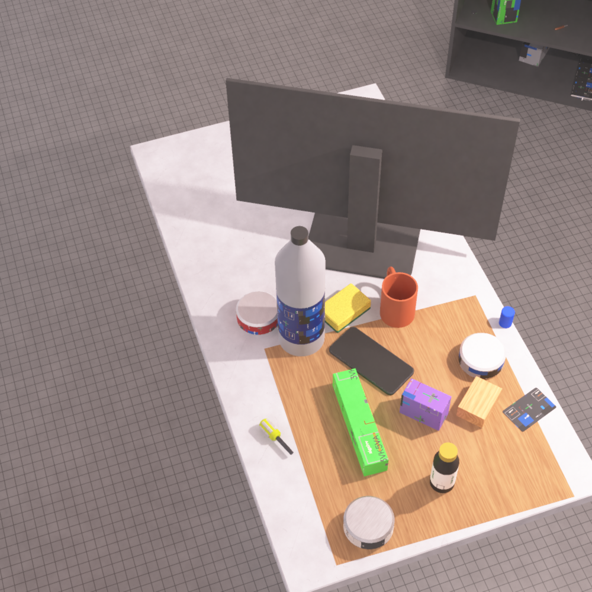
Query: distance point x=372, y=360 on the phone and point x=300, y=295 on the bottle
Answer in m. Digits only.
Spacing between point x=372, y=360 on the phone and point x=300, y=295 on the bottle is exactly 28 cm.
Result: 0.28
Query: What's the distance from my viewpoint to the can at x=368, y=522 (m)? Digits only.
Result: 2.21
